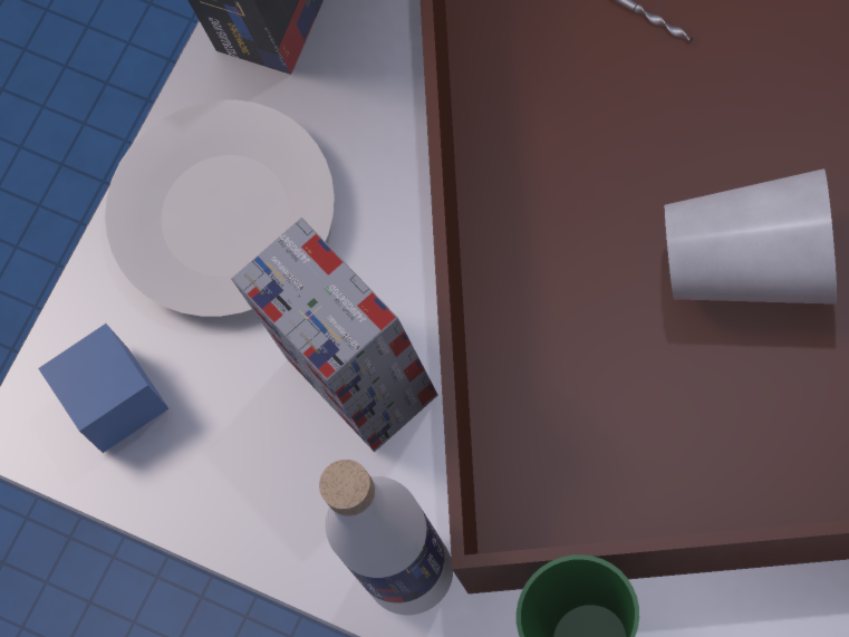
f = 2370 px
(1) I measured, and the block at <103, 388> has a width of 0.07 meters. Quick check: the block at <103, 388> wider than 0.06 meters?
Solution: Yes.
